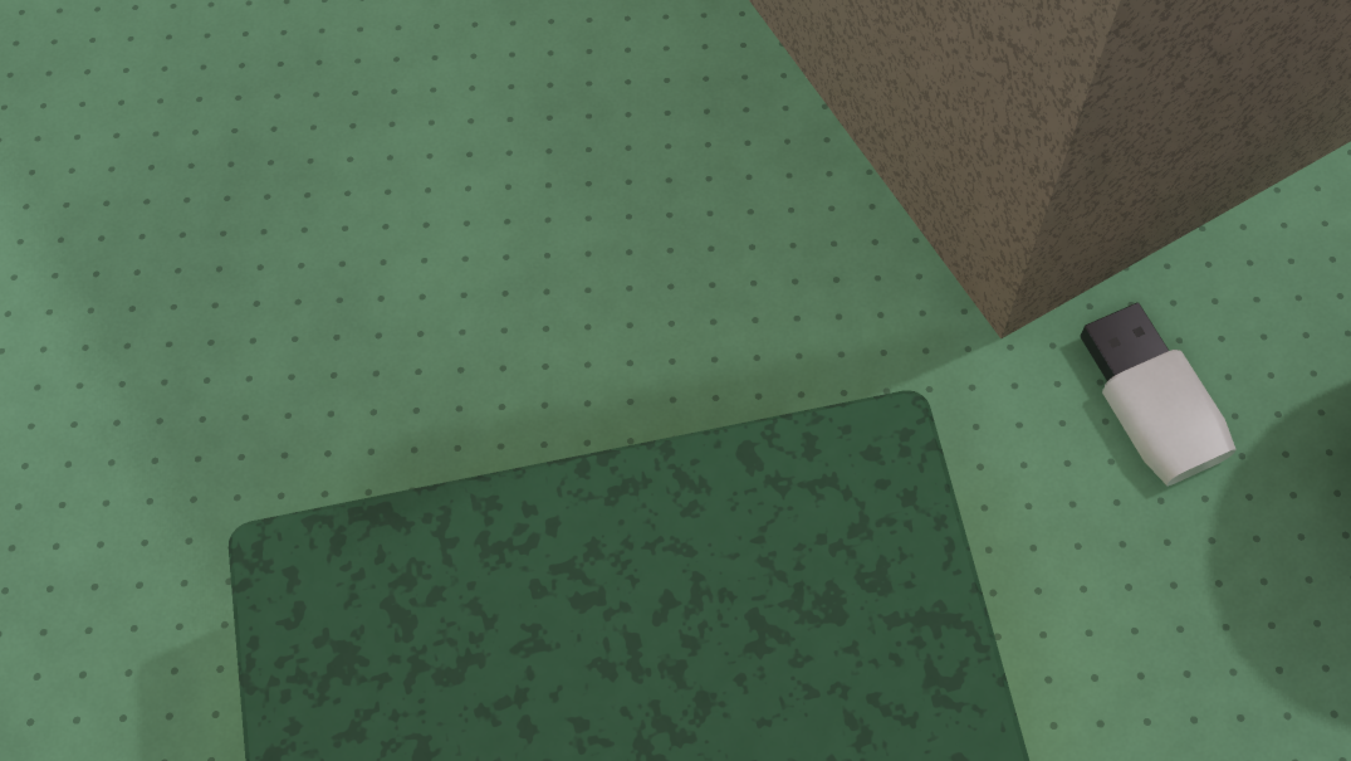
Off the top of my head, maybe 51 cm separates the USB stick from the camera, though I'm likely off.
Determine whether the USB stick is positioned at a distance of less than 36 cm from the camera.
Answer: yes
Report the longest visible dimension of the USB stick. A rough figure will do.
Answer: Approximately 3 cm.
